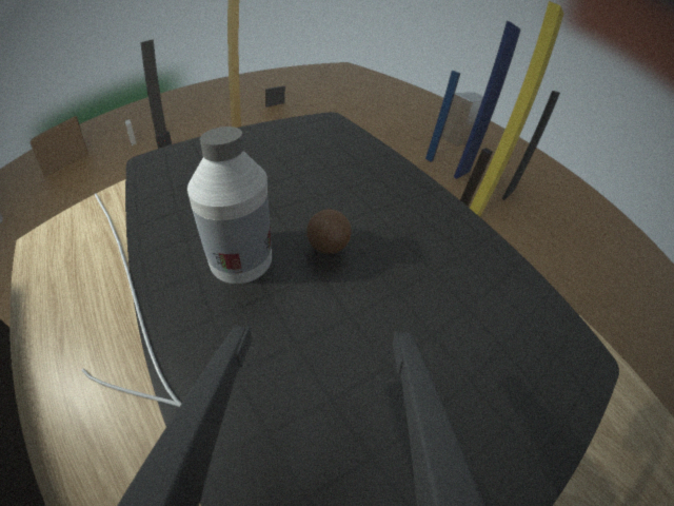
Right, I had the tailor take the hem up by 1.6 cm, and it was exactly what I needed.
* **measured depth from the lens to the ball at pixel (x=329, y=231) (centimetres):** 26
